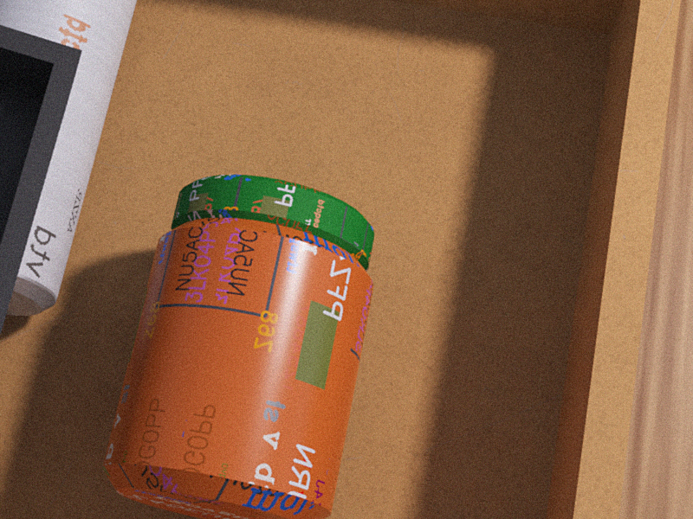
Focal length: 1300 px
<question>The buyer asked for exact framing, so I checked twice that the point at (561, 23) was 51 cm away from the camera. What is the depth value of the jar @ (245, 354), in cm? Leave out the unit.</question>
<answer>39.6</answer>
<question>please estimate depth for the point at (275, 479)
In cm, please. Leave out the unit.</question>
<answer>39</answer>
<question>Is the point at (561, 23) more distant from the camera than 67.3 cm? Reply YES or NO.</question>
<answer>NO</answer>
